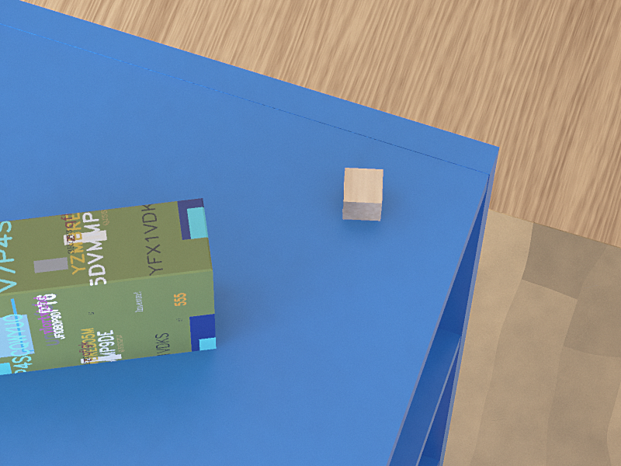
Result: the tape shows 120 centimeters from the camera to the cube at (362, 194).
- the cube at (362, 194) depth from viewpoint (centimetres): 120
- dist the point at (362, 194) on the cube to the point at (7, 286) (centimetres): 20
